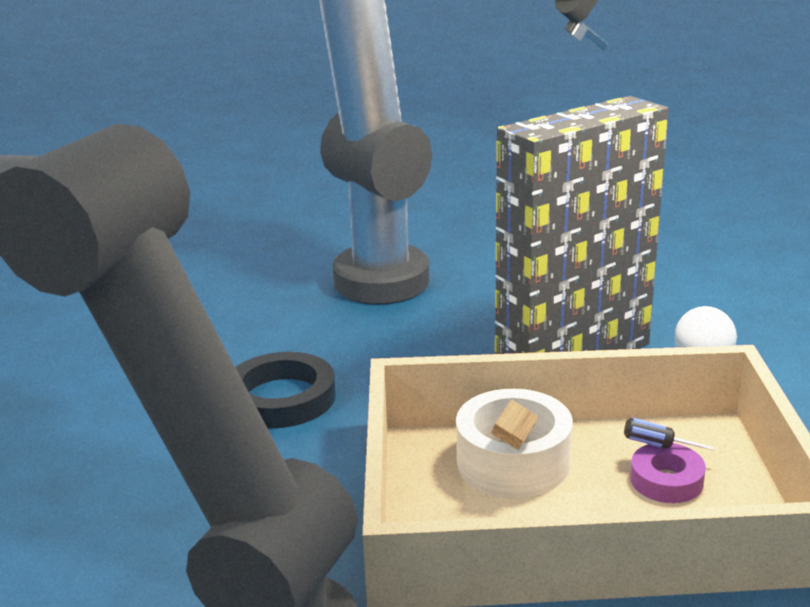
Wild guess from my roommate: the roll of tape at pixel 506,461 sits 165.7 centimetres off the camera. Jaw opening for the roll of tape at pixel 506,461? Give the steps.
Depth ~ 92.7 cm
Edge pixels: (456, 443), (571, 443)
Size in the image = 571 - 456 = 115 px
Focal length ~ 1030 px
Real size = depth * size in the image / focal length = 92.7 * 115 / 1030 = 10.3 cm
